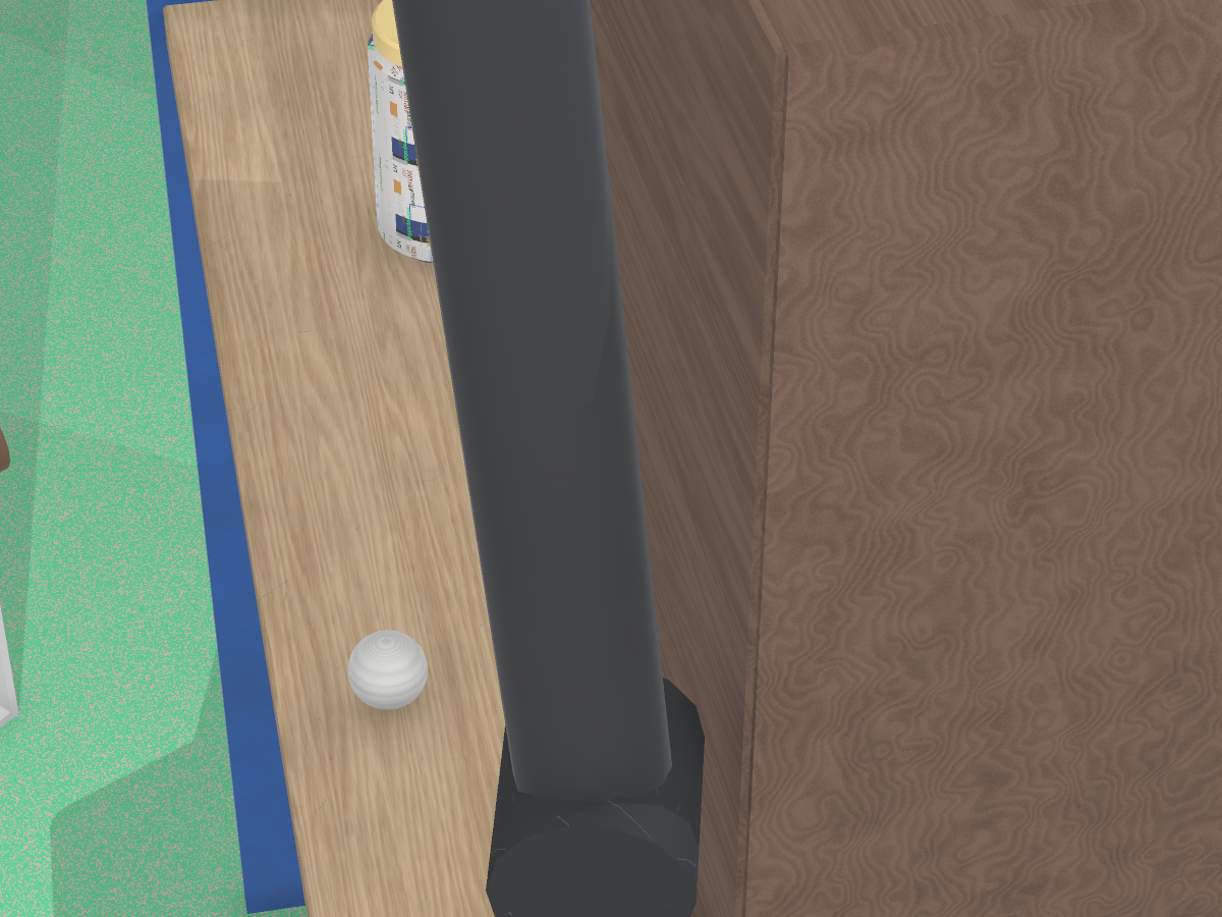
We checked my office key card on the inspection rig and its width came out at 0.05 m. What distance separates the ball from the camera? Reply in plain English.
The depth at the ball is 1.54 m.
